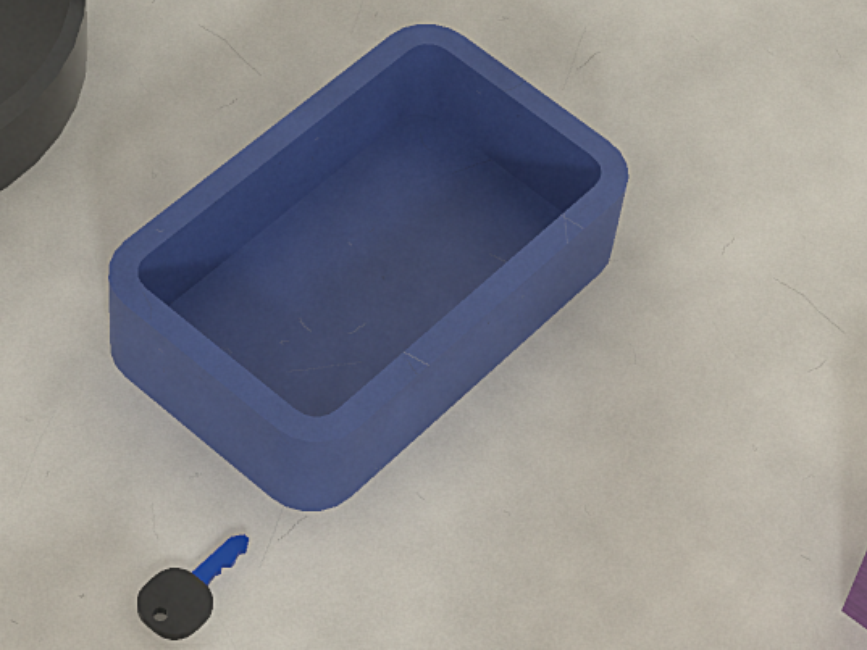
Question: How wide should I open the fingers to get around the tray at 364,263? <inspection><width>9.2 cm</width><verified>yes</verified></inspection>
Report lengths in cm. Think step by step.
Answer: Real span = 9.2 cm (given)
So the width is 9.2 cm.
